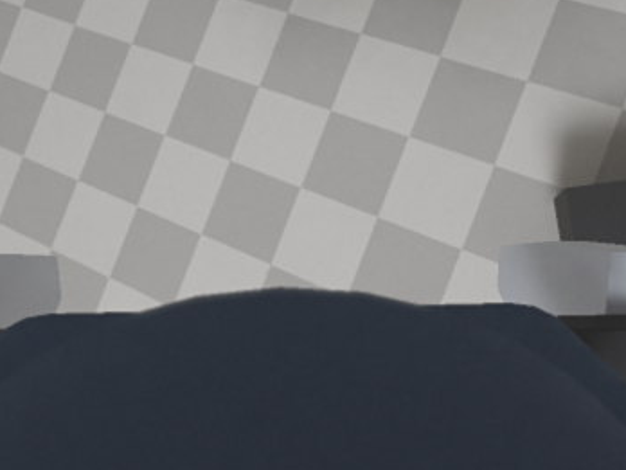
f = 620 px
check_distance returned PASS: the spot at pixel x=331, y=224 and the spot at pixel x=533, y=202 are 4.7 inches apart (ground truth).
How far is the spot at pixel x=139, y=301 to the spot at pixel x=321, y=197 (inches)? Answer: 5.7 inches
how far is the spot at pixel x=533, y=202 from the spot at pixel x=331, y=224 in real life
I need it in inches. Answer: 4.7 inches
